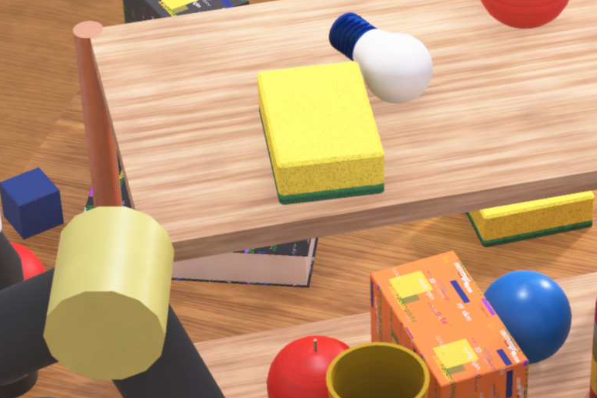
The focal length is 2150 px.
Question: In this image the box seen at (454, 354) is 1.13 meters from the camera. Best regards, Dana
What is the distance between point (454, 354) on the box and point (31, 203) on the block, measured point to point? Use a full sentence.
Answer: Measured point to point, point (454, 354) on the box and point (31, 203) on the block are 0.31 meters apart.

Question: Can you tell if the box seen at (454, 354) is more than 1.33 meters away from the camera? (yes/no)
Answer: No

